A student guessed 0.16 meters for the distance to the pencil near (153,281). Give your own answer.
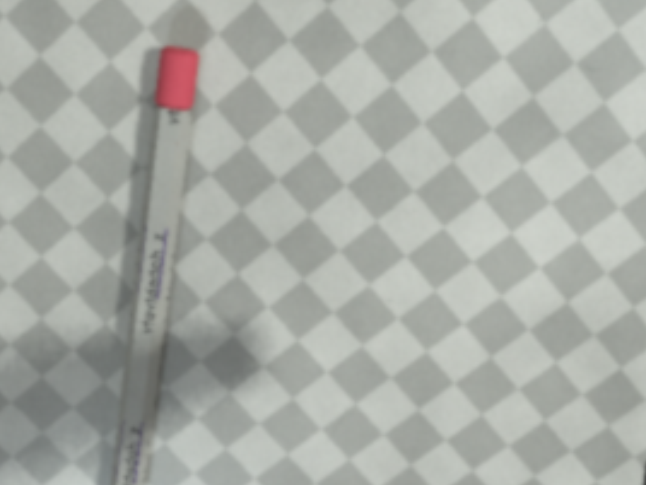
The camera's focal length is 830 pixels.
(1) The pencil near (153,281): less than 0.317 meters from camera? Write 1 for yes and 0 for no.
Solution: 1
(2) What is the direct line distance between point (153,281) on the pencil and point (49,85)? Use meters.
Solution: Straight line: 0.053 meters.
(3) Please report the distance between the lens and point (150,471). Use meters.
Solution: Close to 0.227 meters.
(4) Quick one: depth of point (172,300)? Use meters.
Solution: It's roughly 0.213 meters from the lens.
